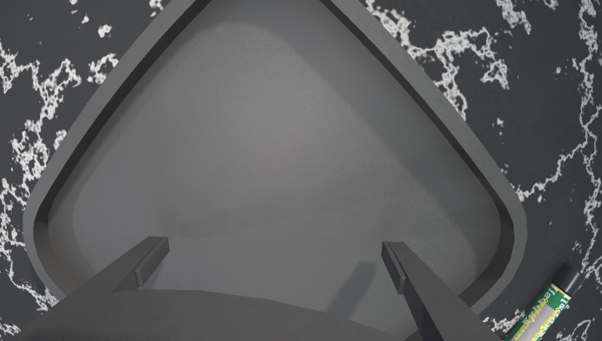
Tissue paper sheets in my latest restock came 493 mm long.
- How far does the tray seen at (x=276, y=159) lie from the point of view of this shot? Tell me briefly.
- Maybe 131 mm.
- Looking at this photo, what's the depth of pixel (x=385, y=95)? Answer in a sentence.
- Its depth is about 126 mm.
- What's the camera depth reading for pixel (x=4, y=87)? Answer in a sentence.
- I'd estimate 125 mm.
